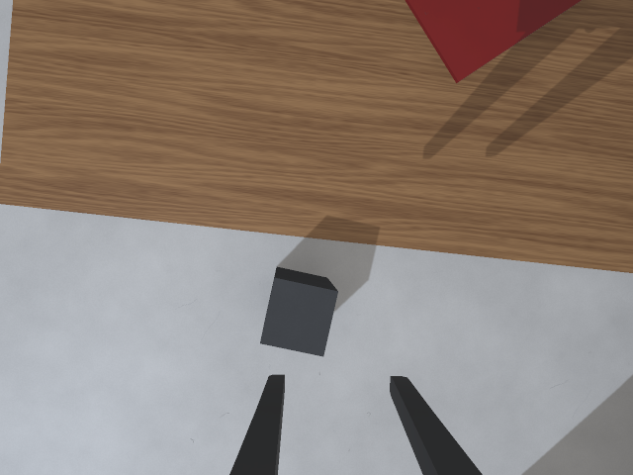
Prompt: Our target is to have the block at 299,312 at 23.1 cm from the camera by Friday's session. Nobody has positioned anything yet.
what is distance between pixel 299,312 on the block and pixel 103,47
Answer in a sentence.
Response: They're about 19.1 cm apart.

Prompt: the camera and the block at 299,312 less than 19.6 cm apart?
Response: yes

